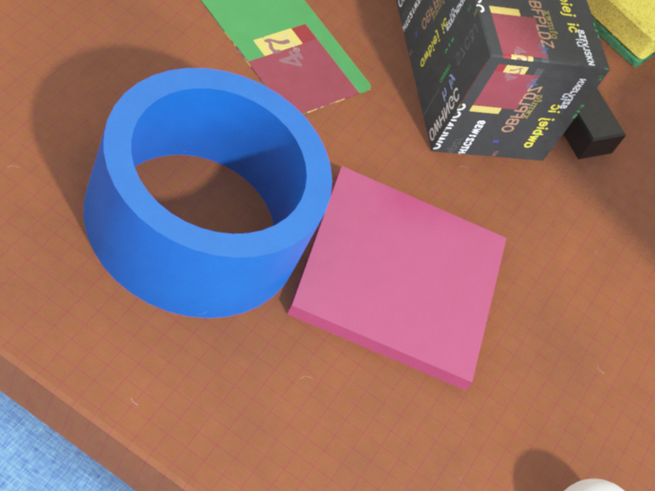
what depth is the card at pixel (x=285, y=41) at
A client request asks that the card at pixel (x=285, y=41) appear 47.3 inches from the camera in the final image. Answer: 26.9 inches
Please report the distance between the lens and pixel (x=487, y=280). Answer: 24.7 inches
